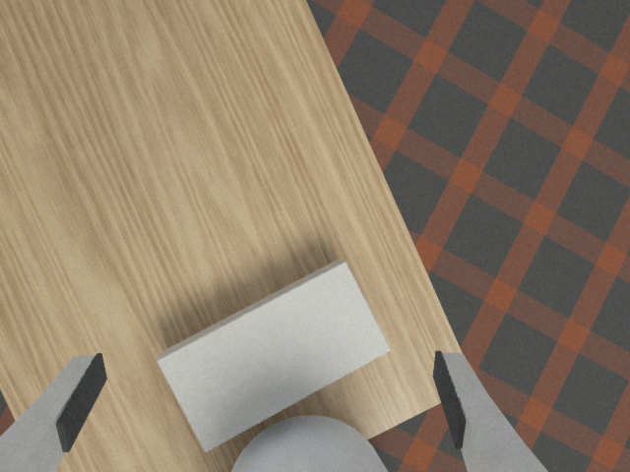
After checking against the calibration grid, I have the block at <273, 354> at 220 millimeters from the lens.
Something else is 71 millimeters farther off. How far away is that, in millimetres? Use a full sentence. It works out to 291 millimeters.
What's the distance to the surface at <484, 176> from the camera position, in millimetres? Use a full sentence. The camera is separated from the surface at <484, 176> by 256 millimeters.
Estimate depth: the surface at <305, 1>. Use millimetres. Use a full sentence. The depth of the surface at <305, 1> is 248 millimeters.
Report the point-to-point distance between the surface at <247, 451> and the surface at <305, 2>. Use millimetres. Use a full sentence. Between the surface at <247, 451> and the surface at <305, 2>, the distance is 200 millimeters.
